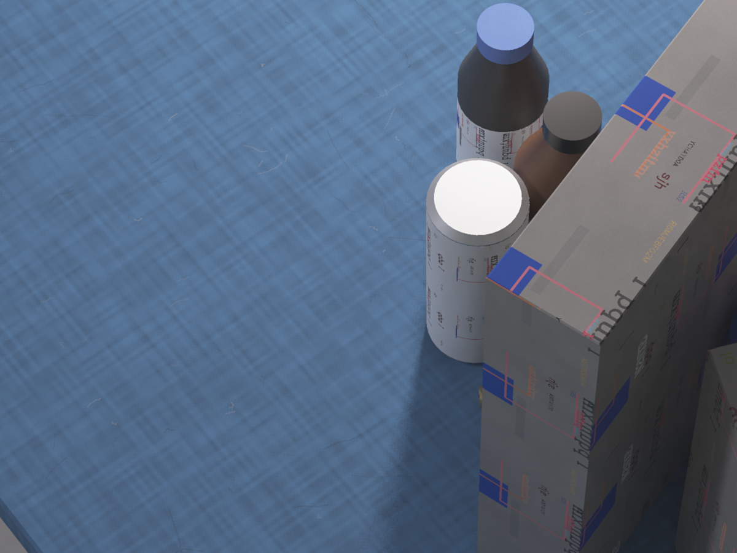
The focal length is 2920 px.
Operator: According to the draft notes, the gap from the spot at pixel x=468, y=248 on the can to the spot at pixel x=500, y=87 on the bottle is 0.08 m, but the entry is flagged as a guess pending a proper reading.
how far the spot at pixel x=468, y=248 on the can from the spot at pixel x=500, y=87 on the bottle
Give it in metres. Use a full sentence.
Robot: The spot at pixel x=468, y=248 on the can and the spot at pixel x=500, y=87 on the bottle are 0.1 m apart.
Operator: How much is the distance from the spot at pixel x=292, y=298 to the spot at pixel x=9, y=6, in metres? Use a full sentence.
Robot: Between the spot at pixel x=292, y=298 and the spot at pixel x=9, y=6, the distance is 0.26 m.
